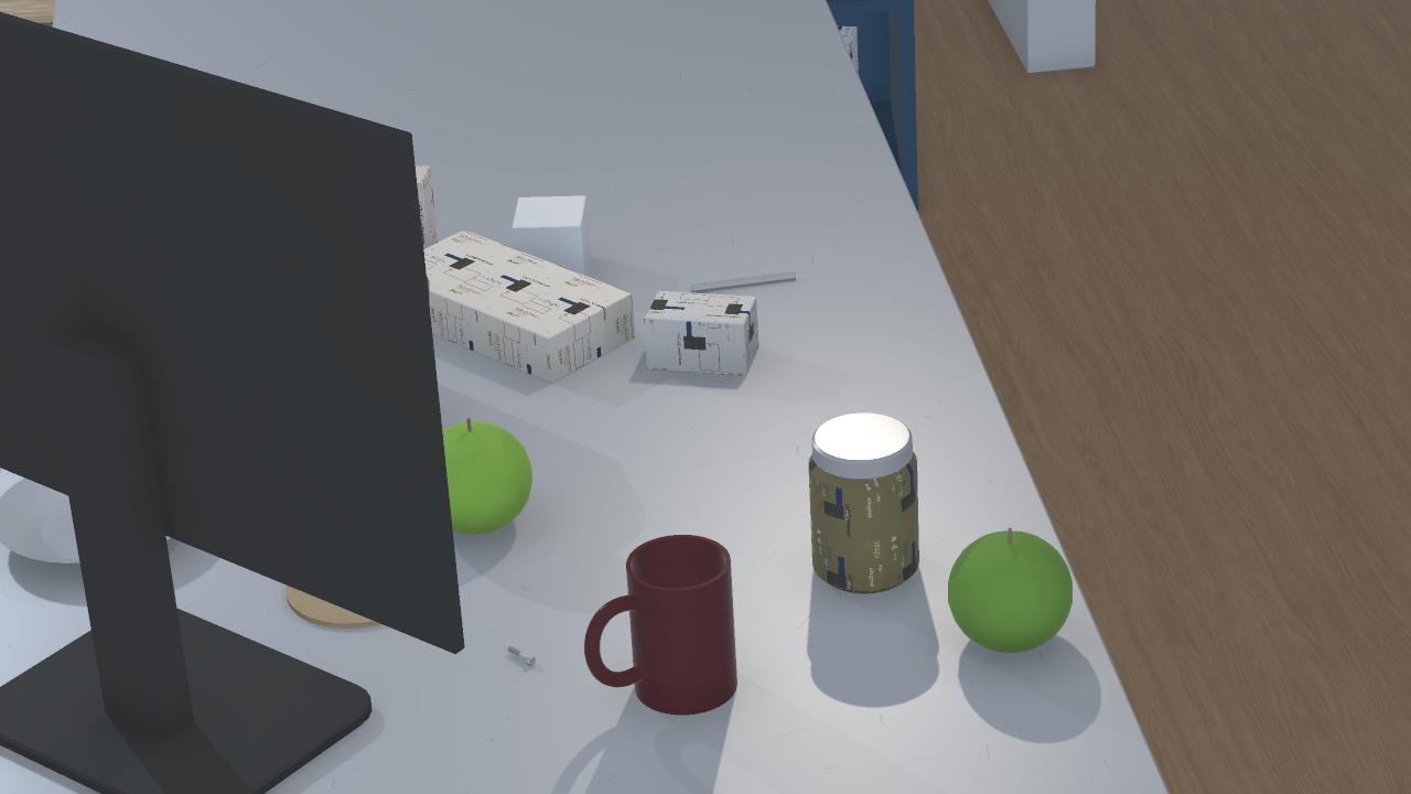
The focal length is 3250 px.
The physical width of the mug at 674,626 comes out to 0.09 m.
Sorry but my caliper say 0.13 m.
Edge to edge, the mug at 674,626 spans 0.13 m.
